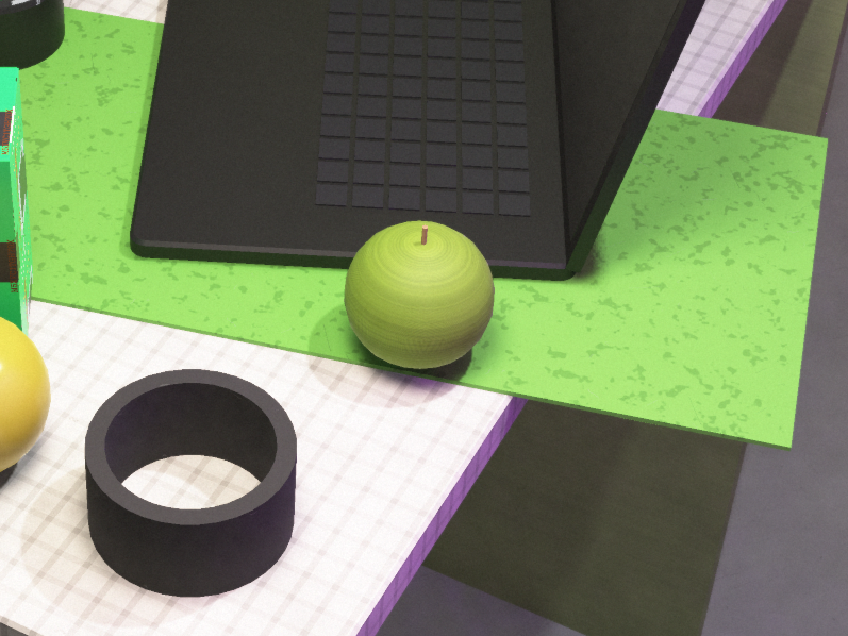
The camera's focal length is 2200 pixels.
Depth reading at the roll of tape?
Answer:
1.016 m
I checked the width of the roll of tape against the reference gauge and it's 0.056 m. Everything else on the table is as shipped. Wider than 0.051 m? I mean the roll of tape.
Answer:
Yes
